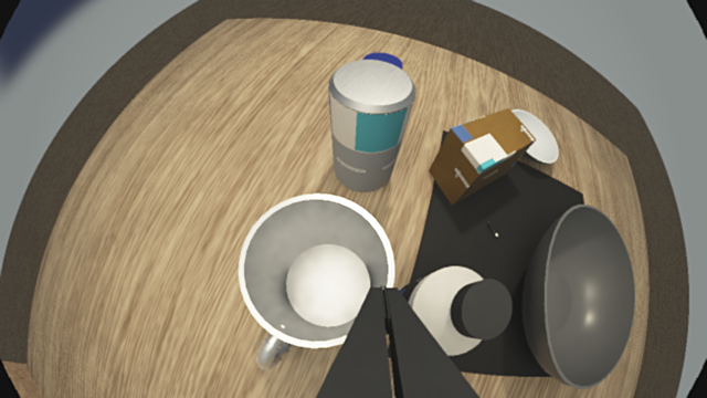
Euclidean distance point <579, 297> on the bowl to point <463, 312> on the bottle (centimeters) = 27
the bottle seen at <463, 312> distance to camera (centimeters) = 9
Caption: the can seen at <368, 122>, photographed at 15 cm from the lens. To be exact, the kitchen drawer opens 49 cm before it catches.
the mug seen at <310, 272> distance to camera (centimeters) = 20
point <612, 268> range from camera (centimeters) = 16
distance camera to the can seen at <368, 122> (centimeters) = 15
